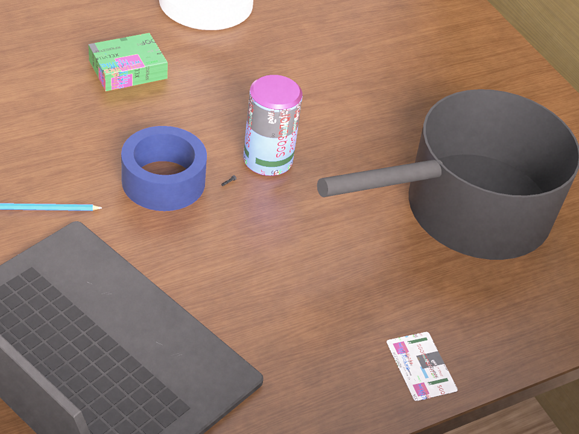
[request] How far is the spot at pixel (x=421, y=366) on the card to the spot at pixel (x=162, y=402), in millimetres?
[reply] 296
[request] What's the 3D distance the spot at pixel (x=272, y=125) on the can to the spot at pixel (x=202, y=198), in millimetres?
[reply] 130
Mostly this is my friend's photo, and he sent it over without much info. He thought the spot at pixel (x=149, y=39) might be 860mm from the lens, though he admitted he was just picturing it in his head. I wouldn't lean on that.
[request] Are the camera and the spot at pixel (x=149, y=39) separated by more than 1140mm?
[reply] yes
